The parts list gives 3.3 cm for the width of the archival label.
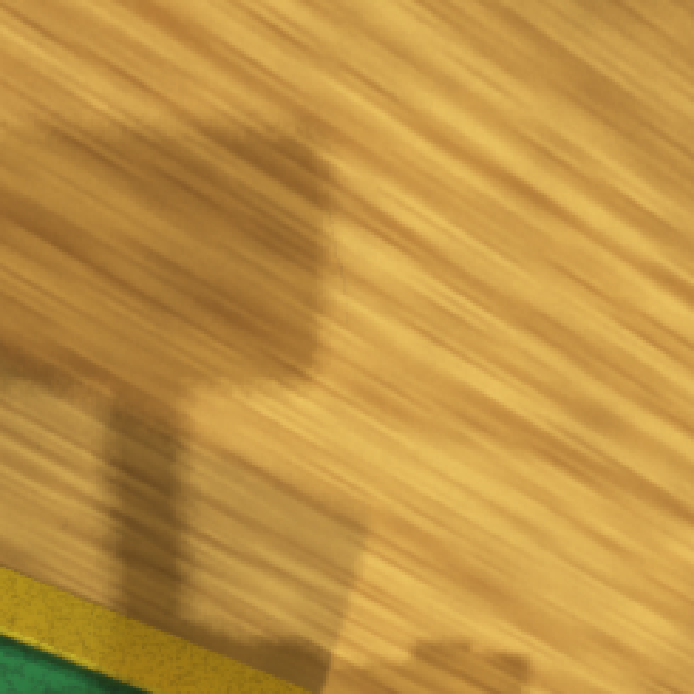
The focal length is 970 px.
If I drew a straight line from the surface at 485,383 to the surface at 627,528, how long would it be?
The straight-line distance between the surface at 485,383 and the surface at 627,528 is 5.4 cm.

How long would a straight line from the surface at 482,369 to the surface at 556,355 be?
The direct distance between the surface at 482,369 and the surface at 556,355 works out to 1.7 cm.

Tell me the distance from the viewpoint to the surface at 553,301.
The surface at 553,301 sits 23.6 cm from the camera.

